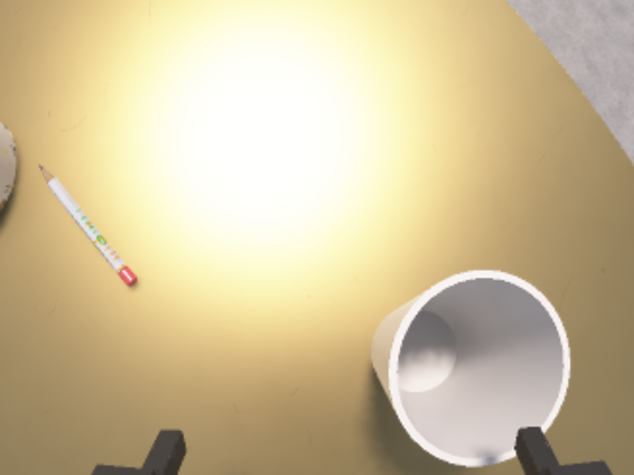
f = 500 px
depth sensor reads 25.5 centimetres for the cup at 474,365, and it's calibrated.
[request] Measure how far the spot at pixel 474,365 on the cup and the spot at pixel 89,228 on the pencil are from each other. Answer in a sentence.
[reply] The direct distance between the spot at pixel 474,365 on the cup and the spot at pixel 89,228 on the pencil works out to 23.1 centimetres.
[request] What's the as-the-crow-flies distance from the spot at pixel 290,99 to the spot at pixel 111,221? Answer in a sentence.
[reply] A straight line from the spot at pixel 290,99 to the spot at pixel 111,221 would be 12.9 centimetres long.
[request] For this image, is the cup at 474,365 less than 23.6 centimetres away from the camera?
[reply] No.
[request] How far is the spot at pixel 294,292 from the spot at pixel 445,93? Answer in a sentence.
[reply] The straight-line distance between the spot at pixel 294,292 and the spot at pixel 445,93 is 15.8 centimetres.
